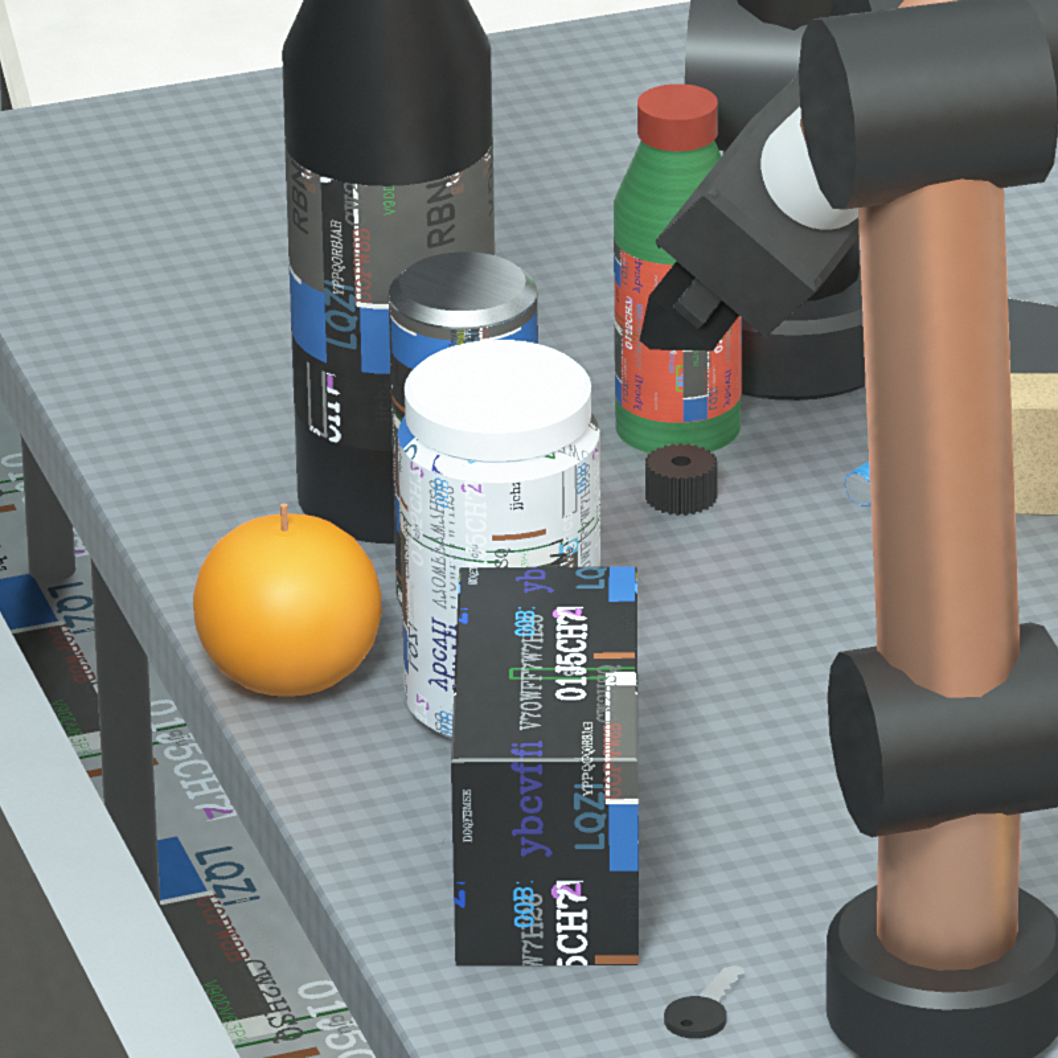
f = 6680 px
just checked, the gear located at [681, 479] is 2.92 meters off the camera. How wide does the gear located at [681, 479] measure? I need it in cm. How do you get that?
Distance from the camera ~ 292.0 cm, as given
Opposite edges: (646, 479), (716, 479)
Size in pixels = 716 - 646 = 70 px
Real size = distance from the camera * size in pixels / focal length = 292.0 * 70 / 6680 = 3.1 cm
